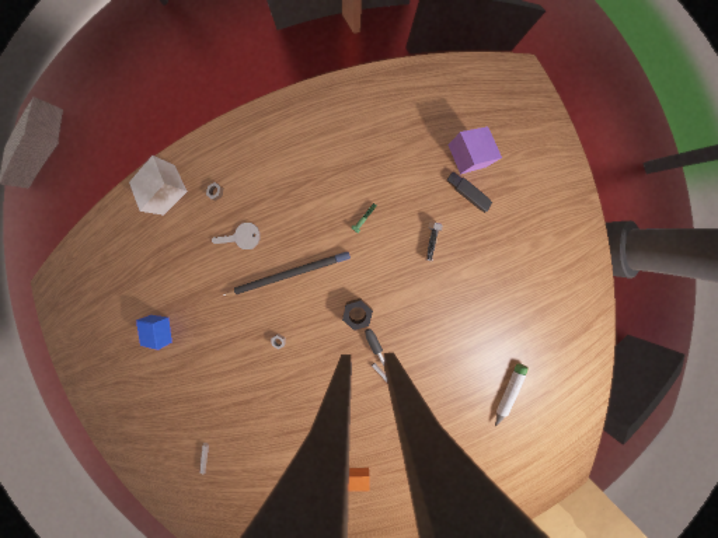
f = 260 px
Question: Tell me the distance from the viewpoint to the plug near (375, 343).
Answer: 24.3 cm, roughly.

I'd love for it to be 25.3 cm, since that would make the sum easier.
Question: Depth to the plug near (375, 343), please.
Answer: Looks like 24.3 cm.

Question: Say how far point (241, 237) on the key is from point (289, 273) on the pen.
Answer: Straight line: 6.2 cm.

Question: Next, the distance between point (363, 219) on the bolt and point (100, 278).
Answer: roughly 37.7 cm

